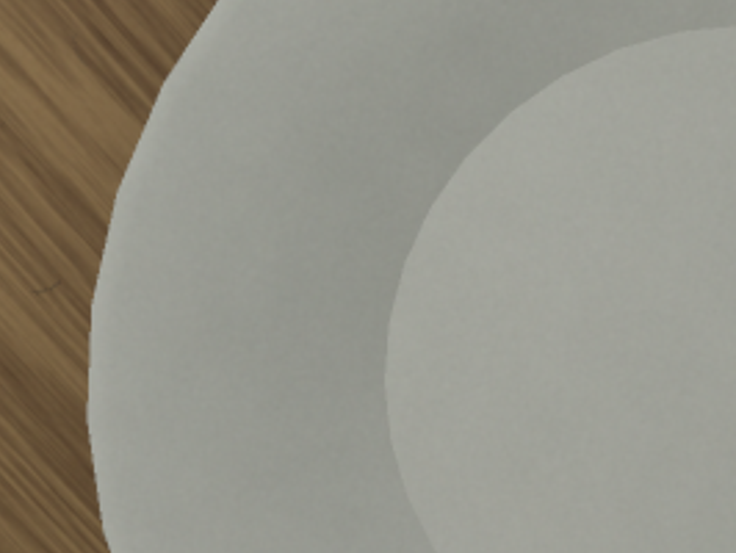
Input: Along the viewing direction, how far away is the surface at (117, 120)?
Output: Around 0.207 meters
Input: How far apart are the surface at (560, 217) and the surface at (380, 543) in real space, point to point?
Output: Around 0.052 meters
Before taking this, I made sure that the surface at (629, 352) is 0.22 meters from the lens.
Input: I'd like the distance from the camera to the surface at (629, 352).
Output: 0.22 meters
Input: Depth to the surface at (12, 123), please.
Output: Around 0.221 meters
